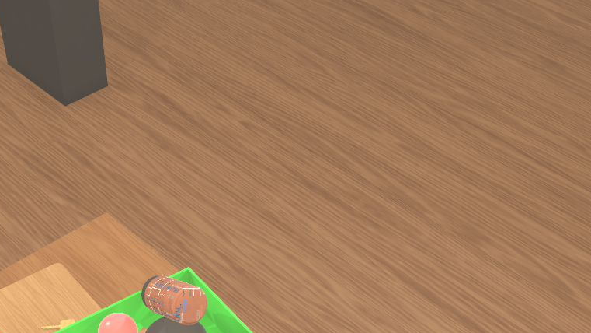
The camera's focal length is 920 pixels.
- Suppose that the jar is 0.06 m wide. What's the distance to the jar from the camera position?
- The camera is 1.4 m from the jar.
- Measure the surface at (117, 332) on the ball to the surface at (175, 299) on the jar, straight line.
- It comes to 0.1 m.
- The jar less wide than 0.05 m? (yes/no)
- No.
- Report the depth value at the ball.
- 1.42 m from the camera.
